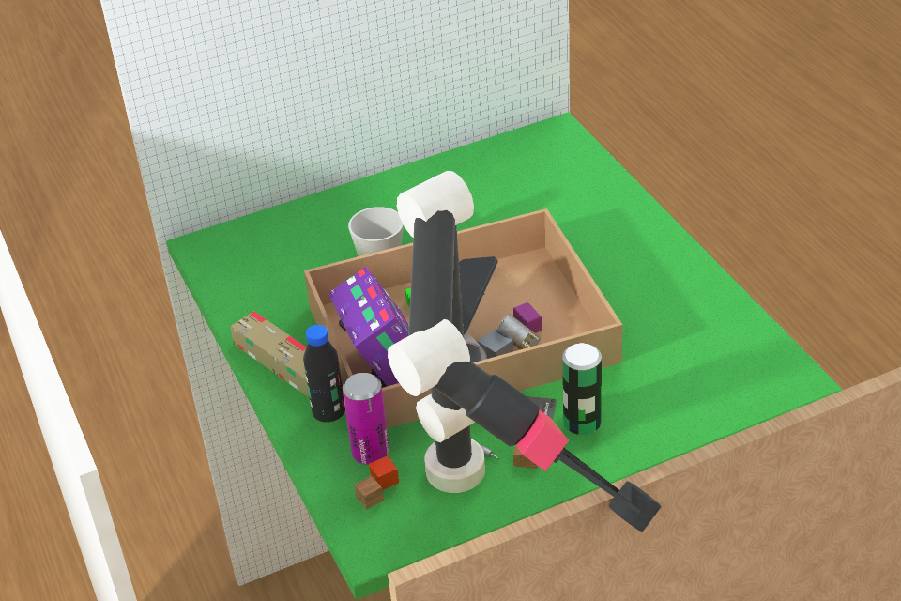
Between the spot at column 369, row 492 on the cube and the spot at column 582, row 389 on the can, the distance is 0.32 m.
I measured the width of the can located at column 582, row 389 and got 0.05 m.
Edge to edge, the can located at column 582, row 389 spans 0.05 m.
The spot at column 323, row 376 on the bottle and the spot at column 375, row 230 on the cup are 0.38 m apart.
